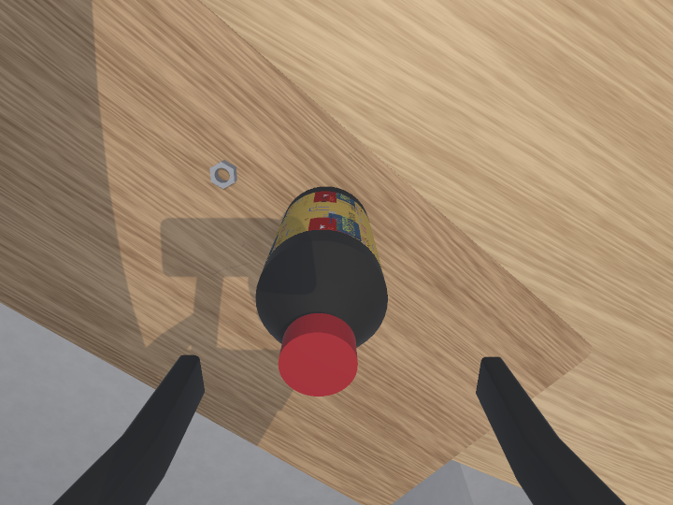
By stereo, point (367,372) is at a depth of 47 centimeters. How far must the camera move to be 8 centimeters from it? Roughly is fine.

39 centimeters

